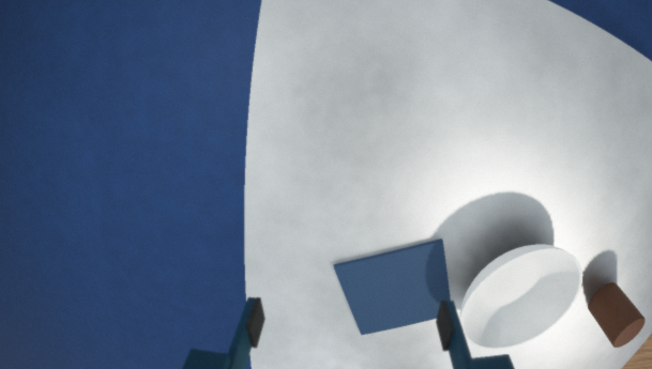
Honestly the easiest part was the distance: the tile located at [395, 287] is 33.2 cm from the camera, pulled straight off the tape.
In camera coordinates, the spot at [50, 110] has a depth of 118.7 cm.
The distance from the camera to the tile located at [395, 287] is 33.2 cm.
